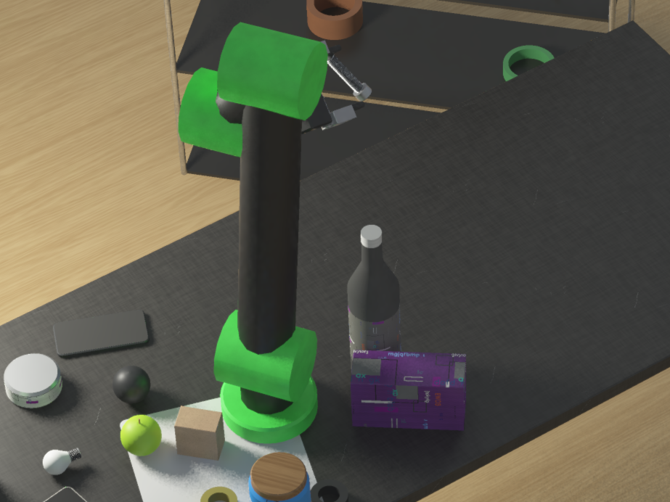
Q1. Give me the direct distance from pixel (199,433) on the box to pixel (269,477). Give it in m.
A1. 0.18 metres

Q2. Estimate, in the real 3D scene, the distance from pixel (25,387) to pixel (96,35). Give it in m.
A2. 1.65 metres

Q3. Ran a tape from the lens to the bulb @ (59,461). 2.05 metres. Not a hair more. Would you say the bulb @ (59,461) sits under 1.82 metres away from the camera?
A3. no

